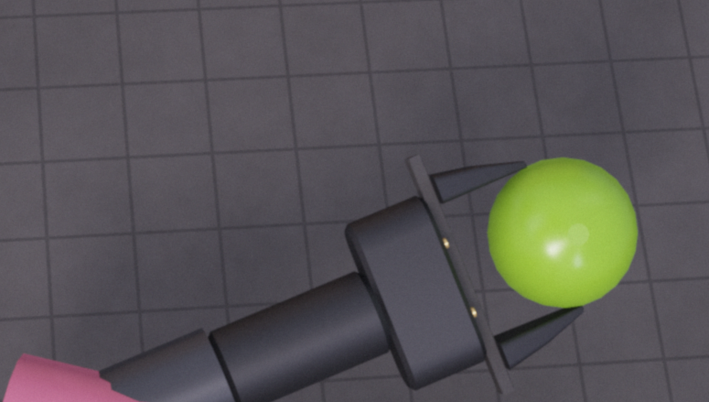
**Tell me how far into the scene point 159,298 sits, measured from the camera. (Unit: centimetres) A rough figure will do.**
126 cm

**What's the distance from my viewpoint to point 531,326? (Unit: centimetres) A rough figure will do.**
113 cm

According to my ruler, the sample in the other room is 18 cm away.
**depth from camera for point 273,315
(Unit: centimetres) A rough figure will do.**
111 cm

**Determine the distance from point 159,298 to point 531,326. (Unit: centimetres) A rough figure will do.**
22 cm

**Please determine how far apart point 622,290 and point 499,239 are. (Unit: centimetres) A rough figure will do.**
18 cm

